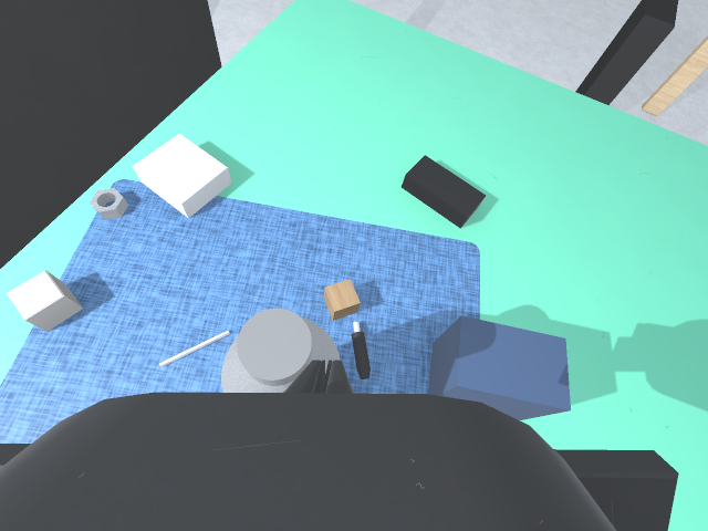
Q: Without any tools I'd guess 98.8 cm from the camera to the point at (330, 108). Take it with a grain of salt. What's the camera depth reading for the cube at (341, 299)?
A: 33.7 cm.
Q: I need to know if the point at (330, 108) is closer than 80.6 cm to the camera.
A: Yes.
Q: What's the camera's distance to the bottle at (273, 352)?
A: 15.6 cm.
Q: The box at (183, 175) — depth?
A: 37.6 cm.
